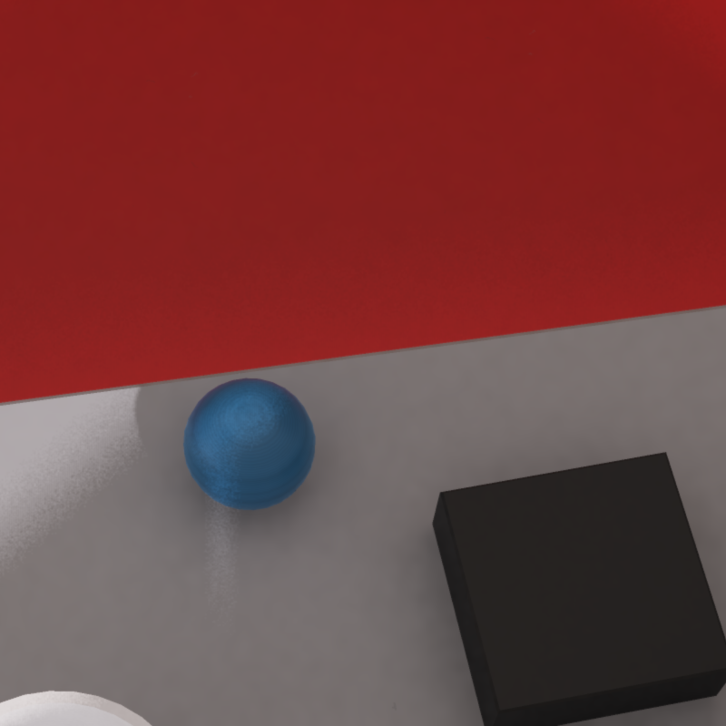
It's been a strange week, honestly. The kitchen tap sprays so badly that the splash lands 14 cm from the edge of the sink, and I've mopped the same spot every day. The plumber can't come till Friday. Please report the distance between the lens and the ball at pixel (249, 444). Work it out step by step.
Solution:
Physical size ≈ 3.9 cm
Edge pixels: (183, 444), (314, 444)
Size in pixels = 314 - 183 = 131 px
Focal length ≈ 1990 px
Depth = focal length * physical size / size in pixels = 1990 * 3.9 / 131 = 59.2 cm
